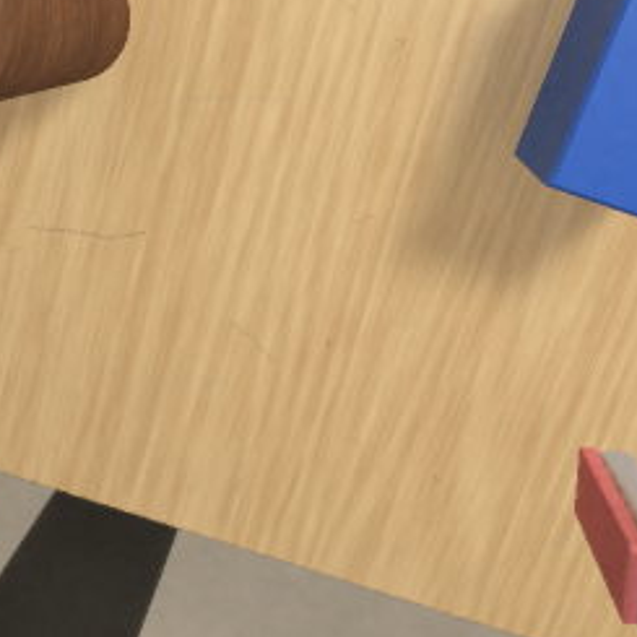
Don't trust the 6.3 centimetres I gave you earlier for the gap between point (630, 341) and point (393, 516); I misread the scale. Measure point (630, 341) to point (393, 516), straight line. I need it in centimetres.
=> Approx. 10.1 centimetres
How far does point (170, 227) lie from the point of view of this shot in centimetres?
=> Approx. 26.9 centimetres
